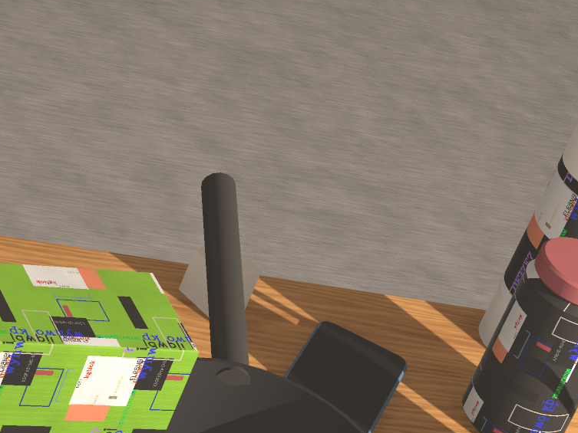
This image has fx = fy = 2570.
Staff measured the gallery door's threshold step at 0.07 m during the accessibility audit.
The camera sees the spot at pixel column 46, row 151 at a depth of 3.09 m.
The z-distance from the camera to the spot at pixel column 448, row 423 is 1.72 m.
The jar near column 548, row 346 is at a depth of 1.67 m.
